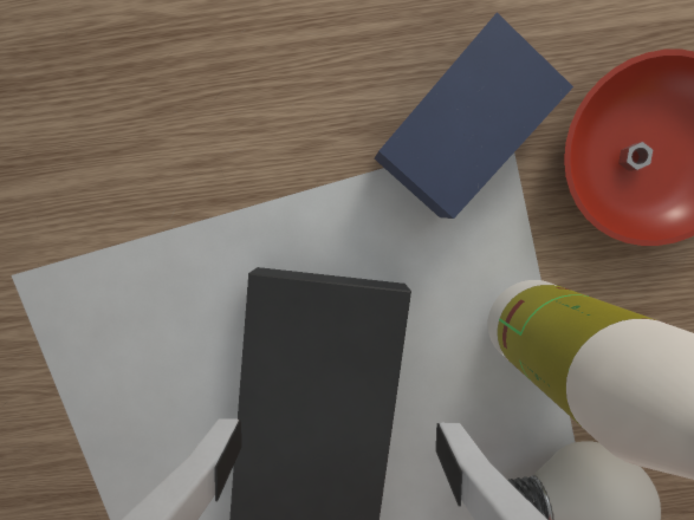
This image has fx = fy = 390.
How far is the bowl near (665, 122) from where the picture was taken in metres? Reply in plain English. Somewhere near 0.222 meters.
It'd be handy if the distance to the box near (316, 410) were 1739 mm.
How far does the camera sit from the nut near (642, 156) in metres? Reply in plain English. Around 0.221 meters.
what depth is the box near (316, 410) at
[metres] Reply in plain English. It's roughly 0.22 meters from the lens.
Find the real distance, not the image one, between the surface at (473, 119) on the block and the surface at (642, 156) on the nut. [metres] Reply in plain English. I get 0.105 meters.
